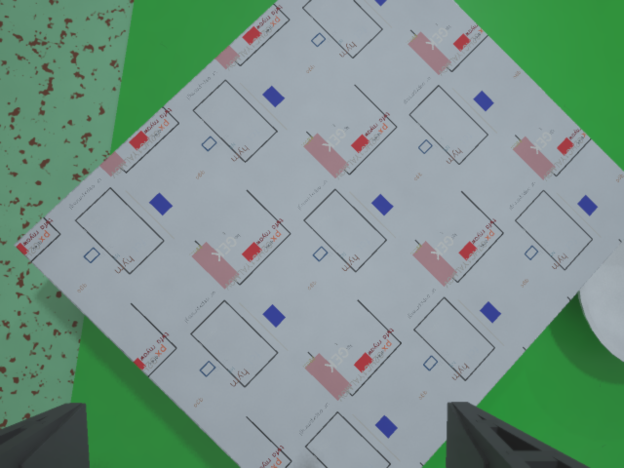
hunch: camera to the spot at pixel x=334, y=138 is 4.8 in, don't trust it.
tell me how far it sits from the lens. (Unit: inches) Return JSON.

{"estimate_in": 8.7}

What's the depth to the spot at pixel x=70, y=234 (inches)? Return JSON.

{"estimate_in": 8.2}

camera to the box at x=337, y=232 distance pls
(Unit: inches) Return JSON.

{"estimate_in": 8.5}

